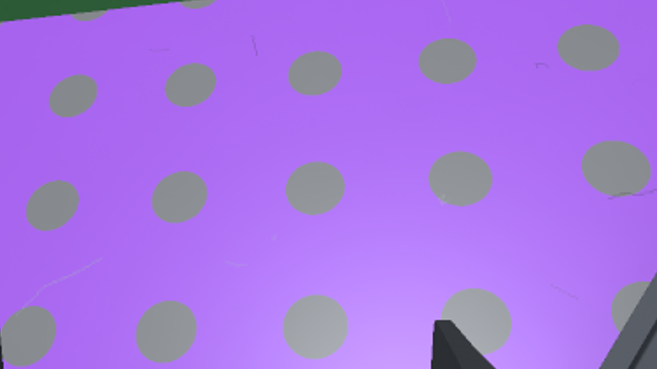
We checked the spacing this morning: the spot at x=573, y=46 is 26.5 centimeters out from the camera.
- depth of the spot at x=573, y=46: 26.5 centimeters
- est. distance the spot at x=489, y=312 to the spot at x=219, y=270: 8.2 centimeters
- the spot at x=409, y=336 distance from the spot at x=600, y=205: 7 centimeters
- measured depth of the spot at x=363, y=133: 26 centimeters
